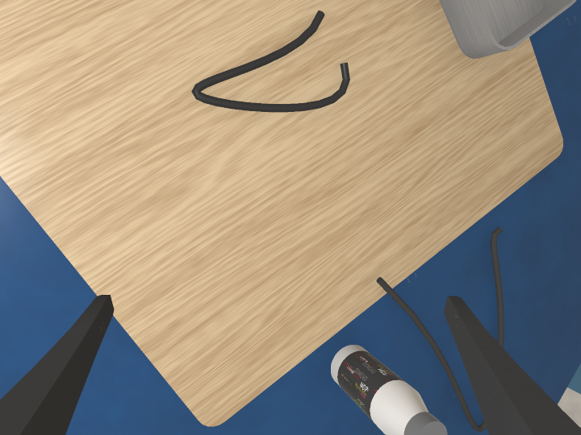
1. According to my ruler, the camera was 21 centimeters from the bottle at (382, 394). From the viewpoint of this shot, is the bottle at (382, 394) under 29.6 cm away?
yep
